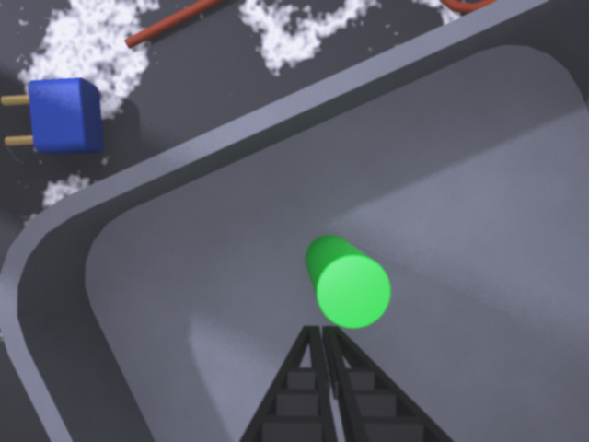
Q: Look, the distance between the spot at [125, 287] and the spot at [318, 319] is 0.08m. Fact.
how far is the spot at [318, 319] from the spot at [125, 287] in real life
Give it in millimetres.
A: 80 millimeters
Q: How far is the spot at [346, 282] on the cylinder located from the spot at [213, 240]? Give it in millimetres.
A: about 75 millimeters
